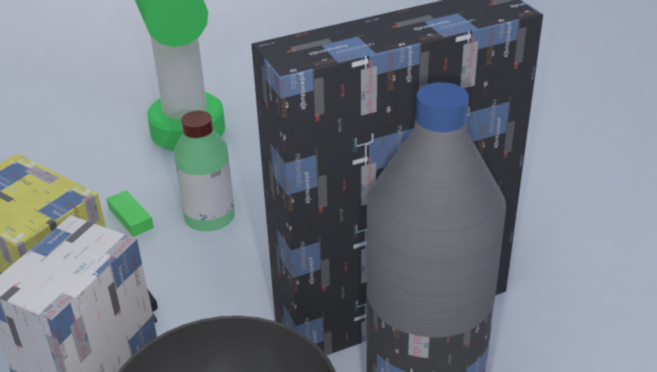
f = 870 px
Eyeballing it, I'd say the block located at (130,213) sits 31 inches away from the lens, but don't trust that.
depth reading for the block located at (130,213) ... 35.7 inches
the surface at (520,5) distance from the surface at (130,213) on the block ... 18 inches
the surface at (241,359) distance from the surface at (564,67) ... 25.8 inches
